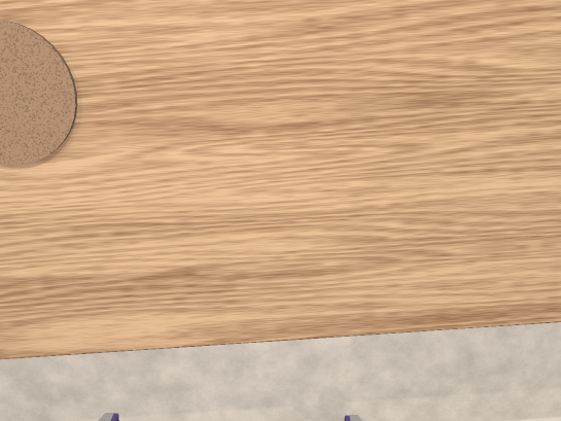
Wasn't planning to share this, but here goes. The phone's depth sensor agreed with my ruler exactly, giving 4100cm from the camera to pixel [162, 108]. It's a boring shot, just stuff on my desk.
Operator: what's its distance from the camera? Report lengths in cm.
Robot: I think there's been a mix-up: it looks like 32.4cm, not 4100cm.
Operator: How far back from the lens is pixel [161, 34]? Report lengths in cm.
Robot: around 31cm
